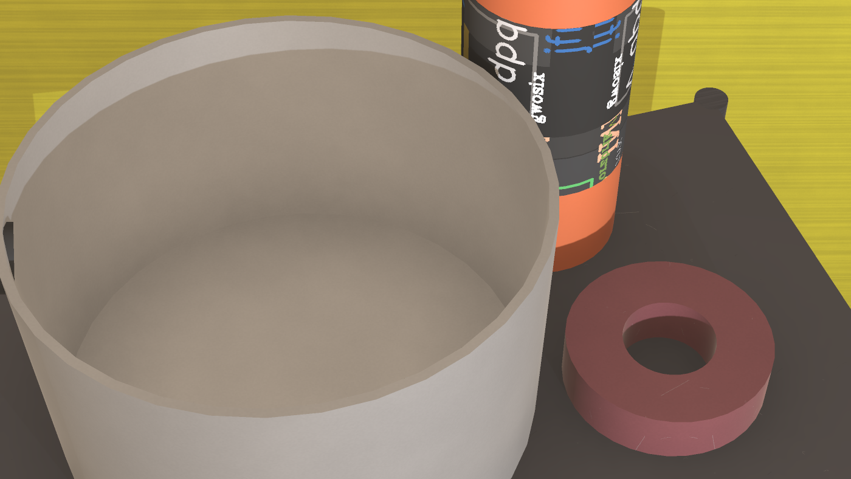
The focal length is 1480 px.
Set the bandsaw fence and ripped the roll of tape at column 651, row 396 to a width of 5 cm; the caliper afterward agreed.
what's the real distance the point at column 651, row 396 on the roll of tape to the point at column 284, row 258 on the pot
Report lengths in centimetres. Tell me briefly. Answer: 10.7 cm
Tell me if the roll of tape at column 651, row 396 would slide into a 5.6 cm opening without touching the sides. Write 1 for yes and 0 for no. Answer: 1
